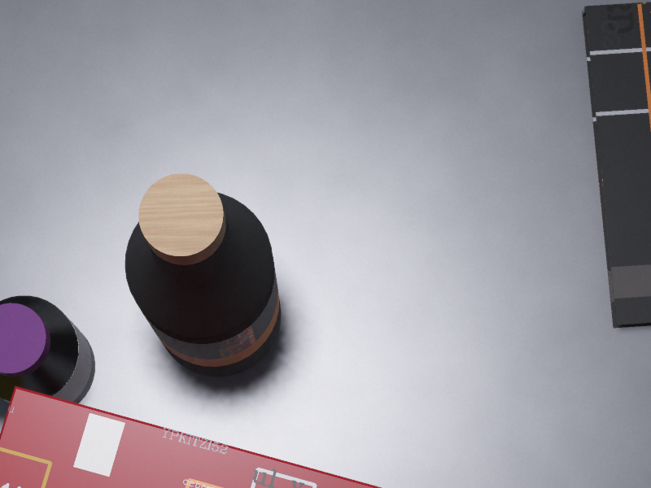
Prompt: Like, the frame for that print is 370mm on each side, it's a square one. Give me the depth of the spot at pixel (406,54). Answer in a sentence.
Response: That's 885mm.

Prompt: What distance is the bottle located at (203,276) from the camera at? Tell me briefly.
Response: Looks like 673mm.

